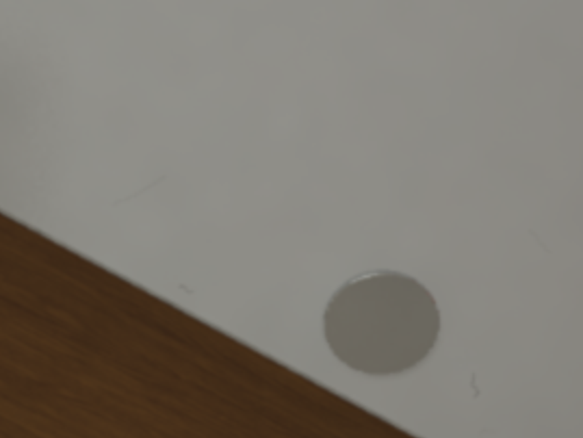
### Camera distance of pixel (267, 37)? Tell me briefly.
The distance between the lens and pixel (267, 37) is 172 millimeters.

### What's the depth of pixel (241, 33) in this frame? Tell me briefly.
The distance from the camera to pixel (241, 33) is 172 millimeters.

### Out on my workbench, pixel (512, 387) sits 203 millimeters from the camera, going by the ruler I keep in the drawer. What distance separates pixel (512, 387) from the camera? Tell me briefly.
Pixel (512, 387) sits 203 millimeters from the camera.

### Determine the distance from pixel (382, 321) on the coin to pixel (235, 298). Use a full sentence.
The Euclidean distance from pixel (382, 321) on the coin to pixel (235, 298) measures 33 millimeters.

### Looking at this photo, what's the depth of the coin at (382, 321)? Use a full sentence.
Along the camera's viewing axis, the coin at (382, 321) is 194 millimeters out.

